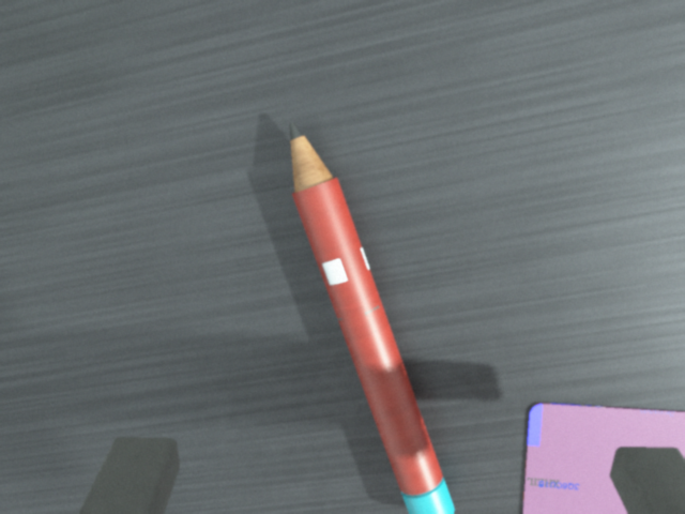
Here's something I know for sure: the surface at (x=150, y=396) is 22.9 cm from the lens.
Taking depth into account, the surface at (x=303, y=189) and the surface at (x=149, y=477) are 9 cm apart.
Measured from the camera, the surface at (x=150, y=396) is 22.9 cm away.
